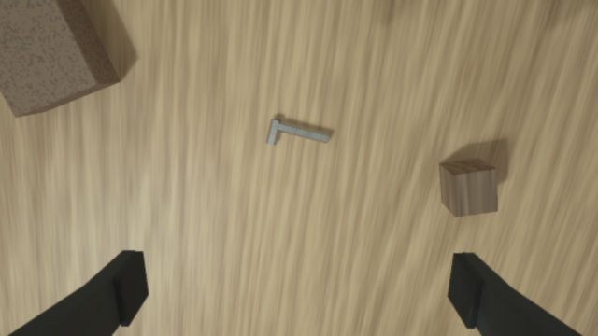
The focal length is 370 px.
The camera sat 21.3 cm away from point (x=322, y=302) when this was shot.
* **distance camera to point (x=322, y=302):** 21.3 cm.
